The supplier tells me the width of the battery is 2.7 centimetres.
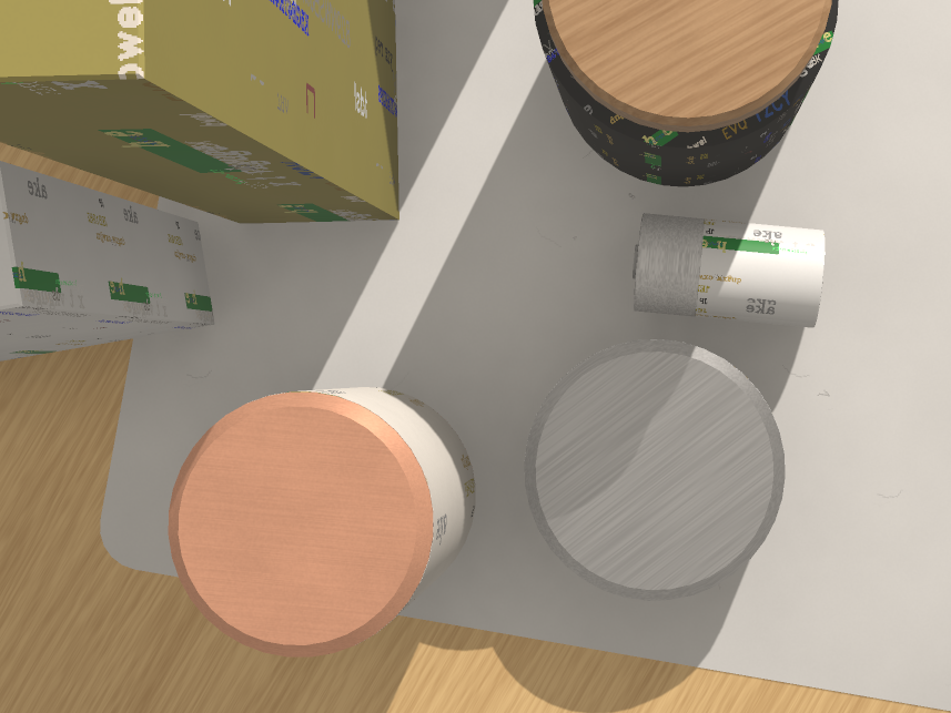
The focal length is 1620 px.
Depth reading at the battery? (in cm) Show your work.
Physical span = 2.7 cm (from the question)
Endpoints: (723, 318), (732, 222)
Apparent span = sqrt((732 - 723)^2 + (318 - 222)^2) = 96 px
Depth = focal length * physical span / apparent span = 1620 * 2.7 / 96 = 45.6 cm
